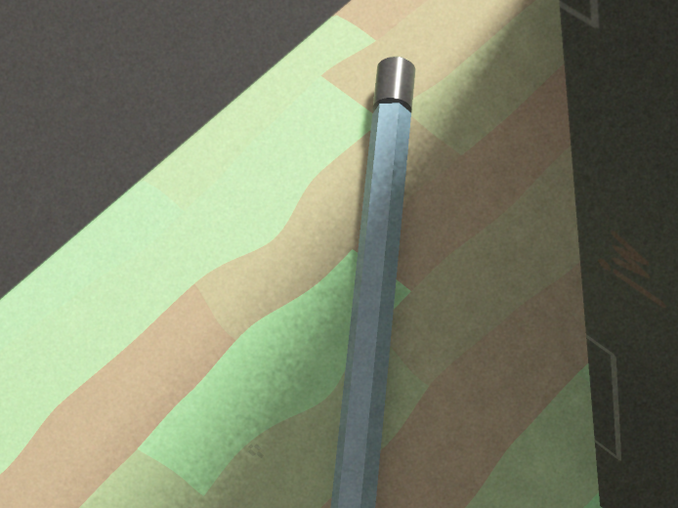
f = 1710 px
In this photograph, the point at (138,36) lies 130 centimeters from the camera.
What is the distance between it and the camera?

130 centimeters

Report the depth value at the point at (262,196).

33.5 centimeters

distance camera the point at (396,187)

32.3 centimeters

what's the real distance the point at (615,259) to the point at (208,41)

109.1 centimeters

